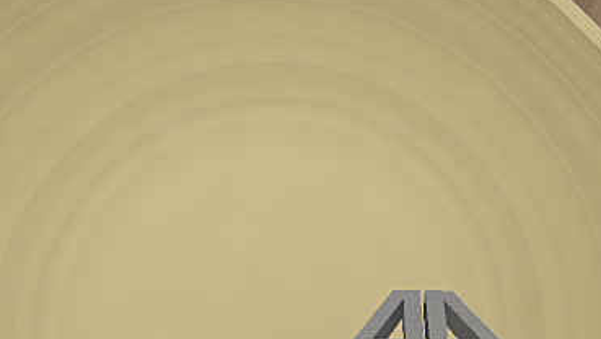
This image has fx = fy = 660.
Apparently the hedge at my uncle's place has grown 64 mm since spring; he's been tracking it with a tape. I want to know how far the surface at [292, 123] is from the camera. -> Roughly 160 mm from the viewpoint.
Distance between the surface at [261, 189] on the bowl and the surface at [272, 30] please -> Somewhere around 37 mm.
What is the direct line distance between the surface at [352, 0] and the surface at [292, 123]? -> Estimated: 33 mm.
